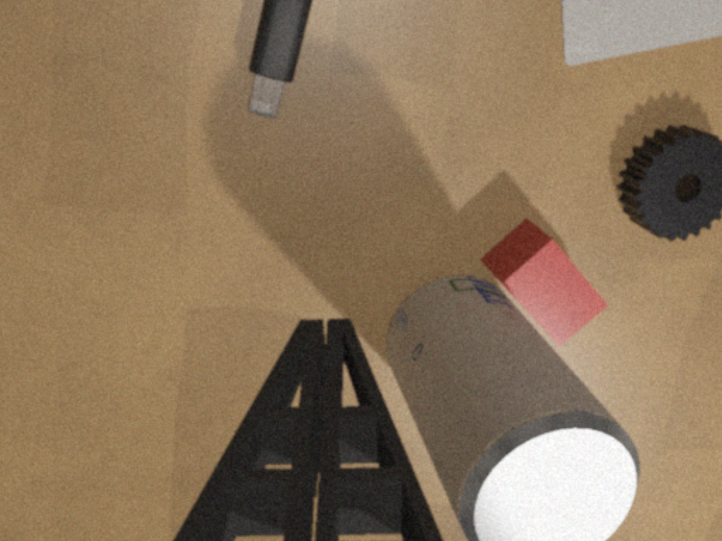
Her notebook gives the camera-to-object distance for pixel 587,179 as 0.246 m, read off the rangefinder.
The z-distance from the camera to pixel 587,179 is 0.246 m.
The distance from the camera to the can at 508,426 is 0.173 m.
